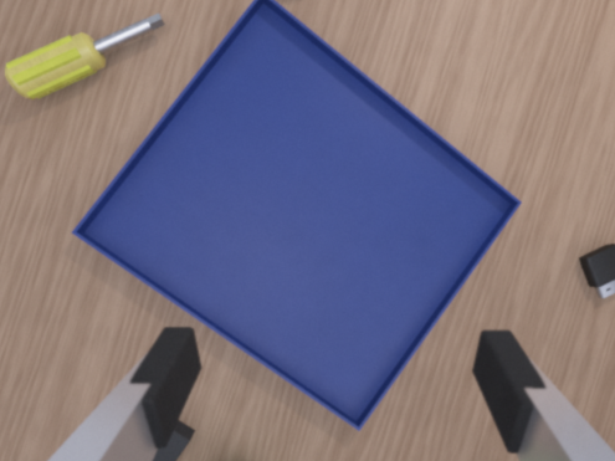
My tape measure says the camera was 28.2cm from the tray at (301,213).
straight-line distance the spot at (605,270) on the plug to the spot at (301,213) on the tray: 24.7cm
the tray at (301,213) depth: 28.2cm
